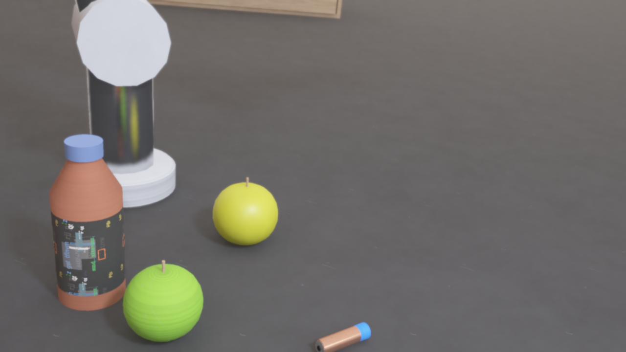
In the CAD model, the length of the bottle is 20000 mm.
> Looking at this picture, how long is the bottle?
It looks closer to 155 mm, so I'd double-check that 20000 mm.
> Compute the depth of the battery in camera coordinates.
511 mm.
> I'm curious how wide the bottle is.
57 mm.
